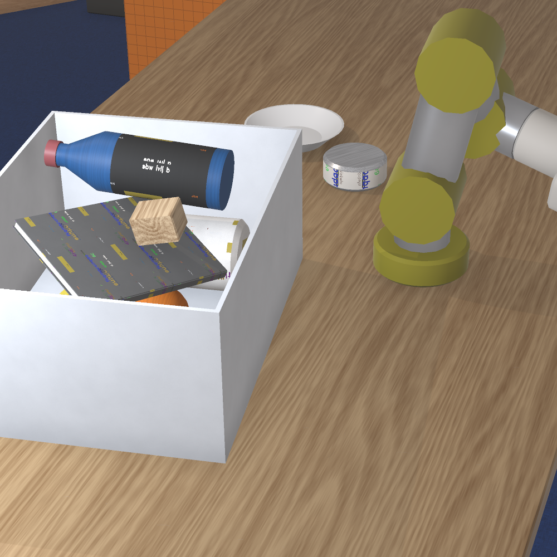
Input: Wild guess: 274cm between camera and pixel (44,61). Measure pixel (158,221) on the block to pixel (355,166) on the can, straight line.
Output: The distance is about 43cm.
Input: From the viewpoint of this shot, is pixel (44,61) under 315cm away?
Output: No.
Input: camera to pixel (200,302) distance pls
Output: Approximately 154cm.
